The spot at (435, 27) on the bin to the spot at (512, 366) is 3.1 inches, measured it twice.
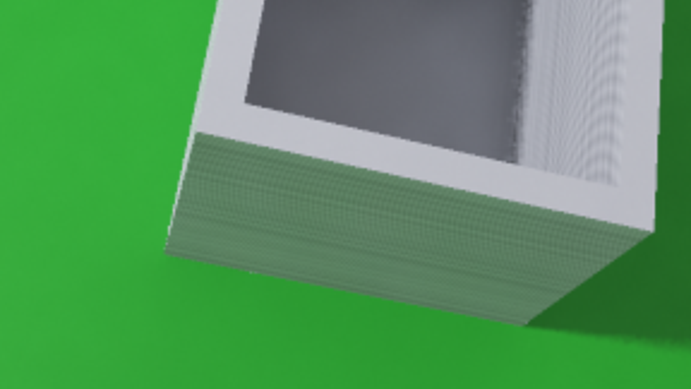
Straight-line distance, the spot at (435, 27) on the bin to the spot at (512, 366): 3.1 inches.
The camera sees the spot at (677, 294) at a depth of 10.6 inches.
